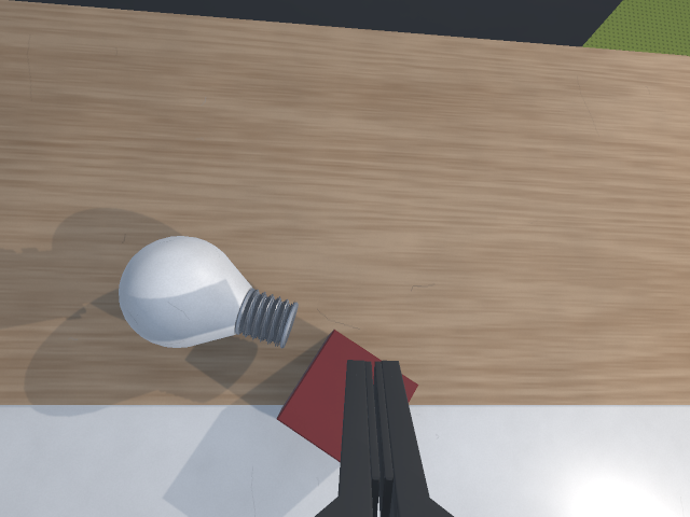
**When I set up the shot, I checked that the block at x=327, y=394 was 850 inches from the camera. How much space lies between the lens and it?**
850 inches can't be right. It looks like about 7.3 inches.

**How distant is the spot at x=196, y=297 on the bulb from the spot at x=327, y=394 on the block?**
3 inches.

